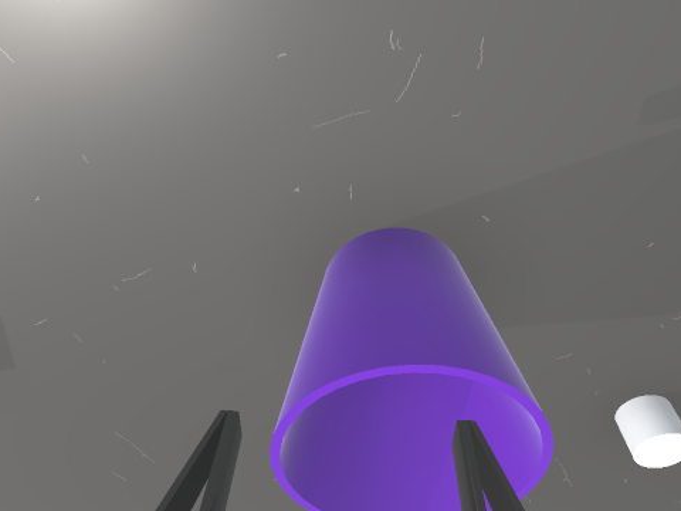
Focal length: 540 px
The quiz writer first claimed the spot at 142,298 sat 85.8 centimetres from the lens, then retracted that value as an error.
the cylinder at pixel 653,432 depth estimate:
24.8 centimetres
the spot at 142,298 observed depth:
23.2 centimetres
